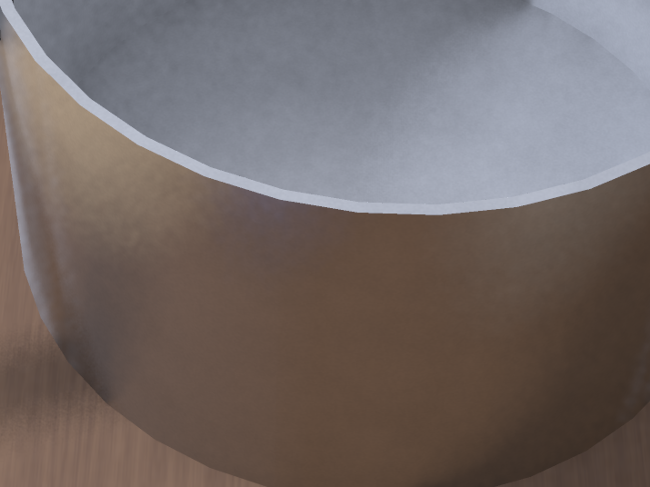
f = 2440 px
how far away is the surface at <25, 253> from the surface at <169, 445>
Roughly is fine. 7 centimeters
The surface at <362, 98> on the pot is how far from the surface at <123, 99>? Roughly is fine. 7 centimeters
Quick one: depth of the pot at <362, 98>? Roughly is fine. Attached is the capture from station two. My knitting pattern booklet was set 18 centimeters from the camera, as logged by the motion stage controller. 70 centimeters
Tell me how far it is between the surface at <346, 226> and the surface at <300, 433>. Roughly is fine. 8 centimeters
